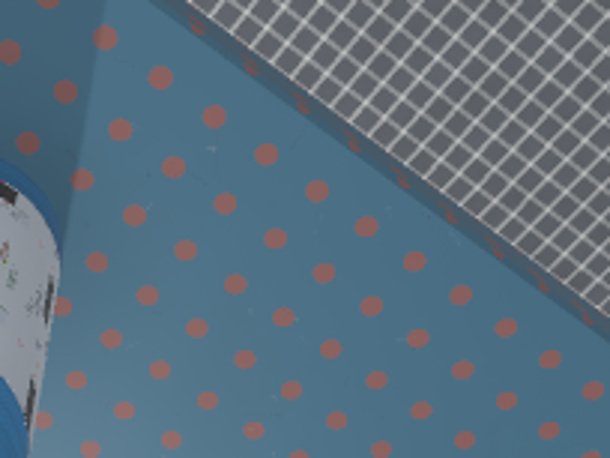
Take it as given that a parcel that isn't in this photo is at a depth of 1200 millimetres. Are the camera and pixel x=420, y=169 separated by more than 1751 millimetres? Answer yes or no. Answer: No
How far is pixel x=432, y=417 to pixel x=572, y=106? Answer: 958 millimetres
